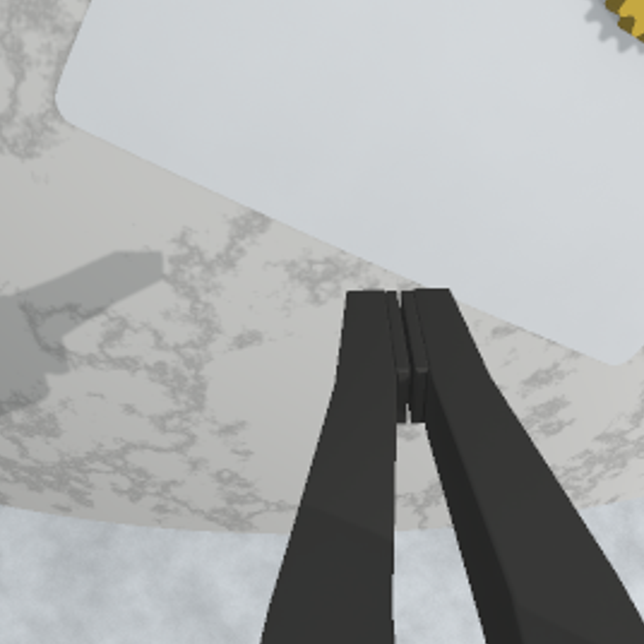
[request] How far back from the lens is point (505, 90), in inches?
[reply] 7 in.
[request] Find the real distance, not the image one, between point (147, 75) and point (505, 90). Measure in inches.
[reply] 4.9 in.
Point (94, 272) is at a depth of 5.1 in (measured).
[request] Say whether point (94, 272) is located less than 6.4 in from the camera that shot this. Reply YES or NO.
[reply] YES.
